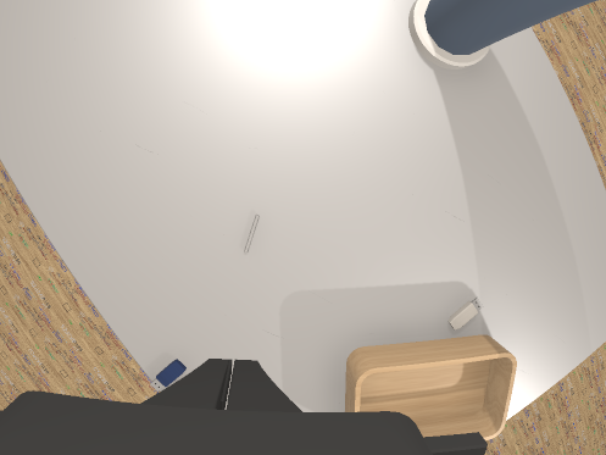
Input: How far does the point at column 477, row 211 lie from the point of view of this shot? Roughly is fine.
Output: 45 cm
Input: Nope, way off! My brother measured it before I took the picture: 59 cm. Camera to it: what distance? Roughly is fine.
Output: 59 cm
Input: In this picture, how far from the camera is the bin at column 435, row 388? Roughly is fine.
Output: 62 cm
